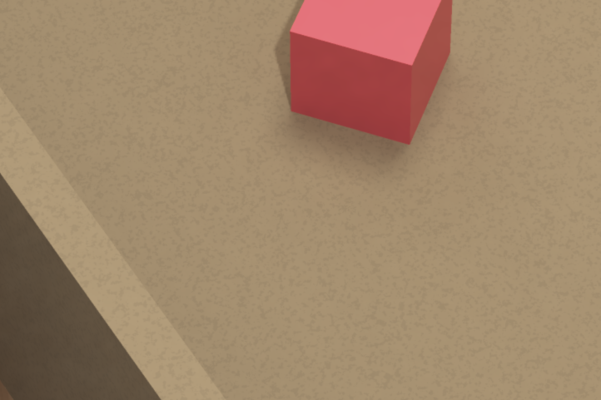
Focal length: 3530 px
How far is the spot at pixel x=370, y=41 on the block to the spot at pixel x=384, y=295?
Going straight from the spot at pixel x=370, y=41 on the block to the spot at pixel x=384, y=295 covers 4.7 cm.
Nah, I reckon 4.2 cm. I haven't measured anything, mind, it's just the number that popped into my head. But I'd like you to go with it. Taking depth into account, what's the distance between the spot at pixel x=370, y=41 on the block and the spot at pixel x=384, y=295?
Measured in 3D, the distance from the spot at pixel x=370, y=41 on the block to the spot at pixel x=384, y=295 is 4.7 cm.
